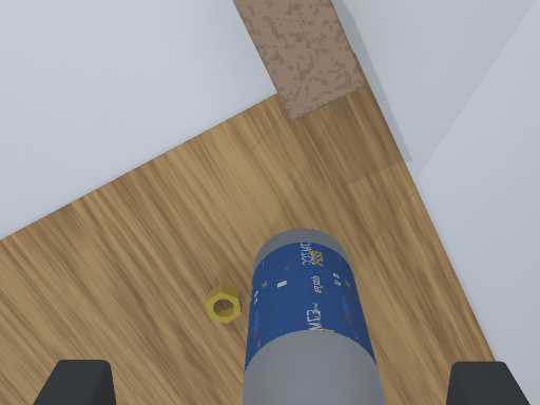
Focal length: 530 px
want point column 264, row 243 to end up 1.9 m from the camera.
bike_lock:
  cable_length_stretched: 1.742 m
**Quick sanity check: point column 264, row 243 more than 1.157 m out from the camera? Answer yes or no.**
no

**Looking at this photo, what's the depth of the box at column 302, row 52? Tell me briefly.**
0.191 m from the camera.

